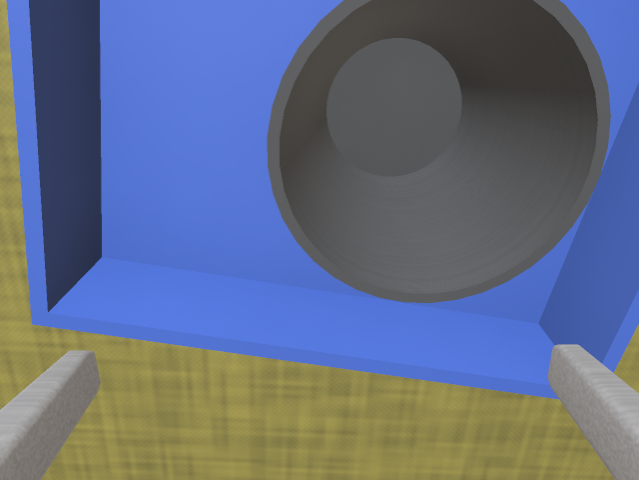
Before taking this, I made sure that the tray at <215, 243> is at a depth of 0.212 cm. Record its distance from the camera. Roughly 0.212 metres. The 0.212 cm figure must have the wrong number or unit.
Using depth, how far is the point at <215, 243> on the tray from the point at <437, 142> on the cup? 0.104 metres
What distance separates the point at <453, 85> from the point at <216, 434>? 0.211 metres
